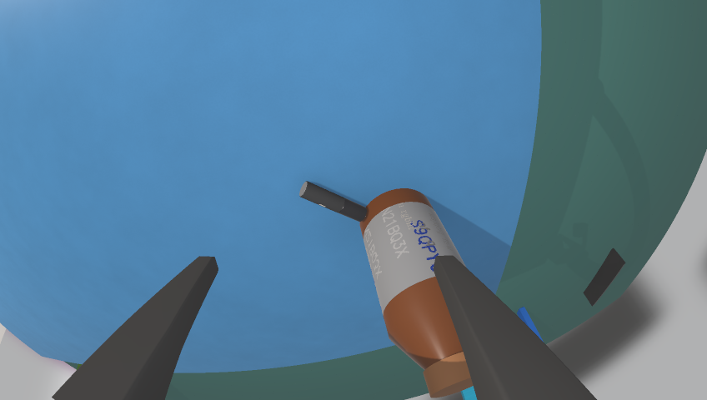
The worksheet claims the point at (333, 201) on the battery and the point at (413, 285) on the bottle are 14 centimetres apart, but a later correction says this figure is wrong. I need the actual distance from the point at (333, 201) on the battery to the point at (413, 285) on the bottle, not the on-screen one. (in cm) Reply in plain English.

They're about 7.1 centimetres apart.

